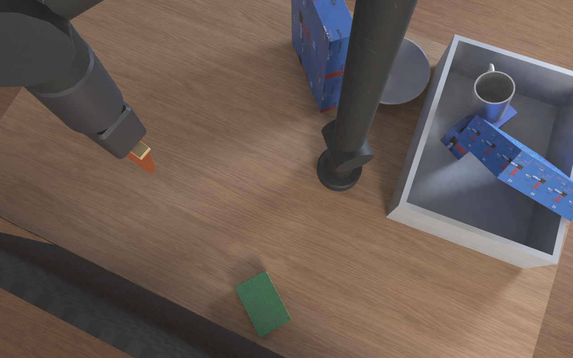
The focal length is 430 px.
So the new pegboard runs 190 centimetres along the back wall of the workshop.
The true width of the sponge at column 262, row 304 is 7.2 centimetres.
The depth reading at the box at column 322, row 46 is 77.8 centimetres.
